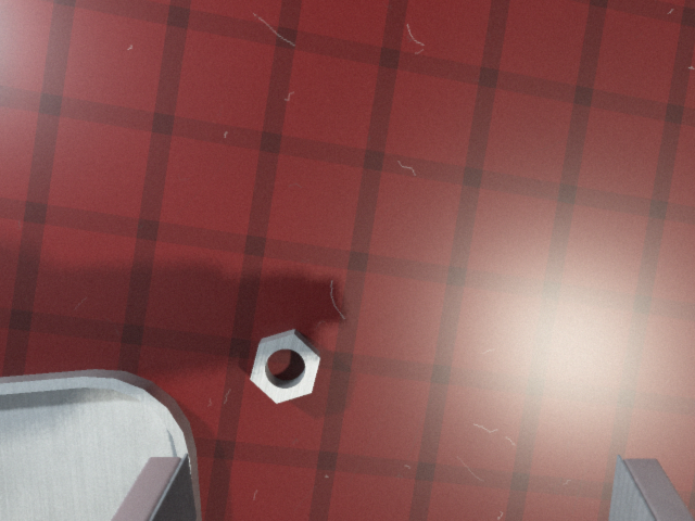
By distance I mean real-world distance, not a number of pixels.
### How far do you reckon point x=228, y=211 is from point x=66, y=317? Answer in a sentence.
Going straight from point x=228, y=211 to point x=66, y=317 covers 7.9 centimetres.

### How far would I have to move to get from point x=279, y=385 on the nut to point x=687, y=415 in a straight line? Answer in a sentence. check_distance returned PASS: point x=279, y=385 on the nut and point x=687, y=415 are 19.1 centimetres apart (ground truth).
The direct distance between point x=279, y=385 on the nut and point x=687, y=415 works out to 19.1 centimetres.

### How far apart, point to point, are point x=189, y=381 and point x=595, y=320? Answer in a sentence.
In the real scene, point x=189, y=381 and point x=595, y=320 are separated by 18.3 centimetres, point to point.

